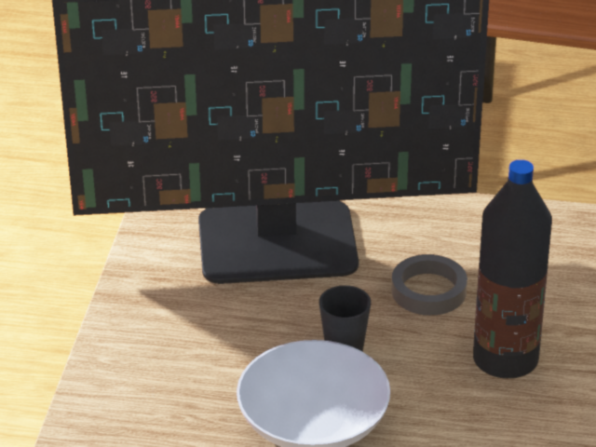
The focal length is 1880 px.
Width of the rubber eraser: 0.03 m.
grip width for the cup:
0.06 m.
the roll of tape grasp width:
0.1 m.
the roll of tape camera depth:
2.55 m.
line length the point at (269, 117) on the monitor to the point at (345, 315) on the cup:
0.29 m.
